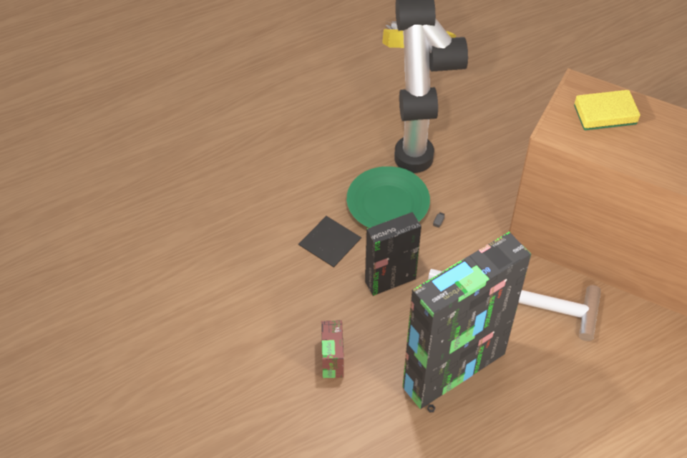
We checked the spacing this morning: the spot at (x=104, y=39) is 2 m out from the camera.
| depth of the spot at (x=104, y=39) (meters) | 2 |
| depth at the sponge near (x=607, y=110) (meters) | 1.48 |
